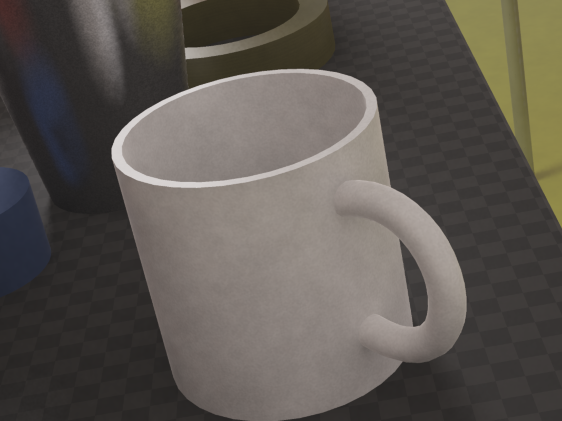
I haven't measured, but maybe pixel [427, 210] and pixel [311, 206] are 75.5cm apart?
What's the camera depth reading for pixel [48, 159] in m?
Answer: 0.48 metres
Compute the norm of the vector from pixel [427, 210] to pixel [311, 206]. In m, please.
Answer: 0.13 metres
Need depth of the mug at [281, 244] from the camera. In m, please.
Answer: 0.319 metres
